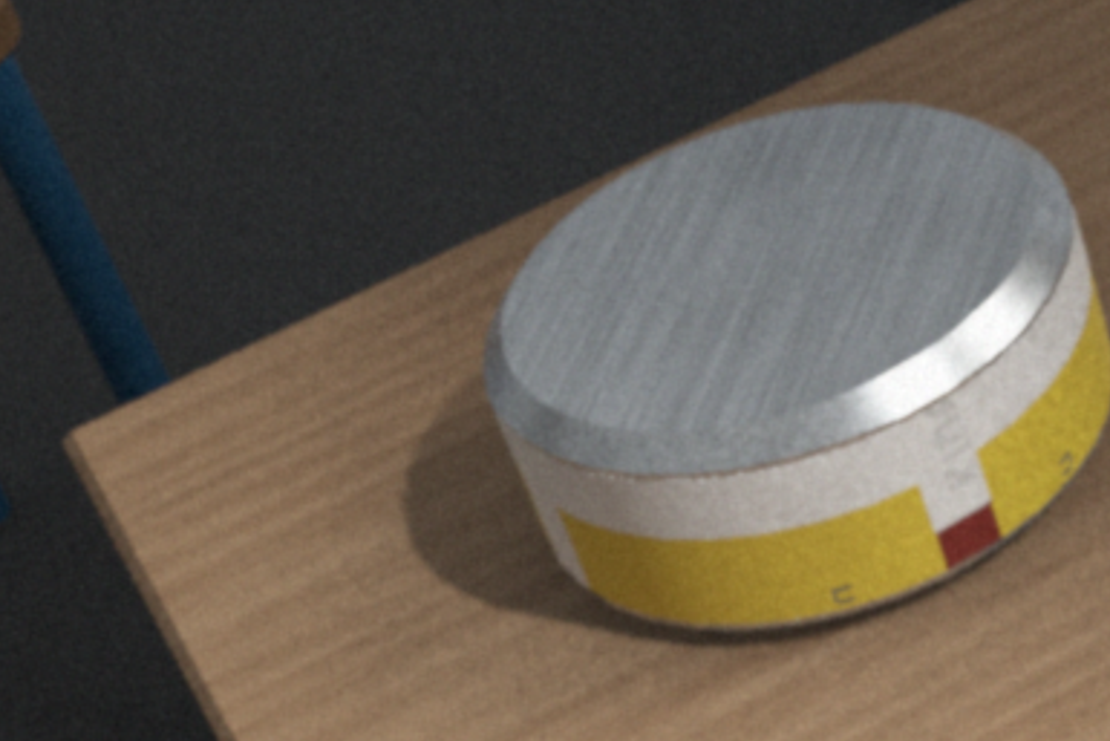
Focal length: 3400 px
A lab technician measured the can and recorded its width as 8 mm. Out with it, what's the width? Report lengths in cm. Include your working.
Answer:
8 mm can't be right, so I'll go by the picture.
Depth ≈ 45.9 cm
Edges: (517, 464), (1089, 273)
Size in pixels = √((1089 - 517)² + (464 - 273)²) = 603 px
Real size = depth · size in pixels / focal length = 45.9 · 603 / 3400 = 8.1 cm
